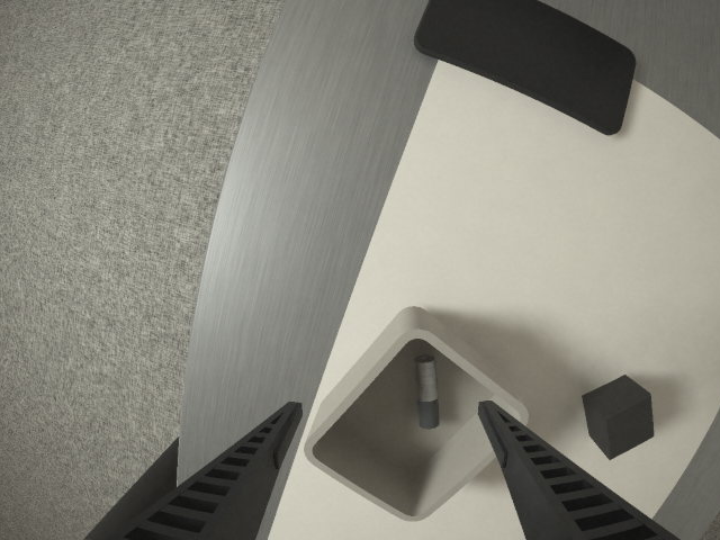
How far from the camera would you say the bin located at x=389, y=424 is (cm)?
26.8 centimeters
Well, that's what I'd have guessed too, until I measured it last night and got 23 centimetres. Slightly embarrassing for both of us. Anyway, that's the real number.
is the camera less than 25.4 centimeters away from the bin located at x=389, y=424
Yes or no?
yes
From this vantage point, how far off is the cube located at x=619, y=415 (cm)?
18.5 centimeters
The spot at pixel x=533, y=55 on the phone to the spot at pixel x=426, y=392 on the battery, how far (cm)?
20.2 centimeters
